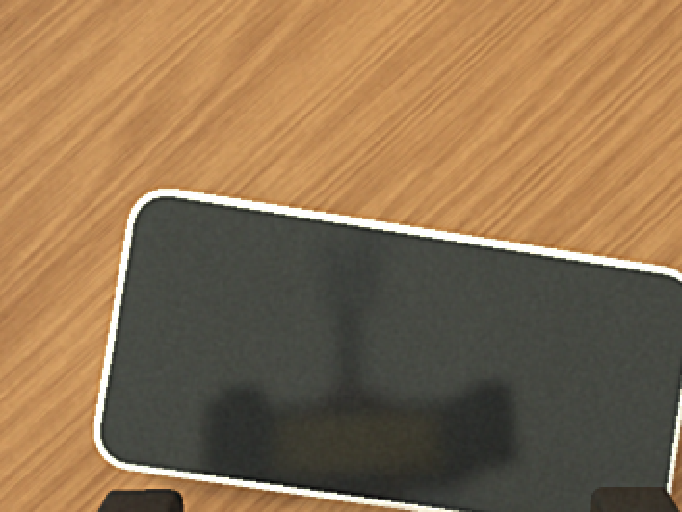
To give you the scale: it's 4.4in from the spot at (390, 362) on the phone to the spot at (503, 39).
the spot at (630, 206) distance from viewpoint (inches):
9.1
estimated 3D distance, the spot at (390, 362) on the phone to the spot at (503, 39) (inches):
4.4
